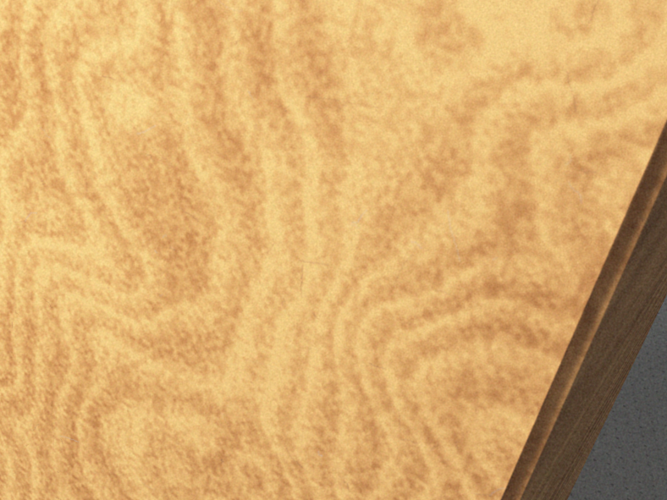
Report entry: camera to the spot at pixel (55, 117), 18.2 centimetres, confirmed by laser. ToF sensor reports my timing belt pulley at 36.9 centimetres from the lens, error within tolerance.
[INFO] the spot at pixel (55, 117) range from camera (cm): 18.2
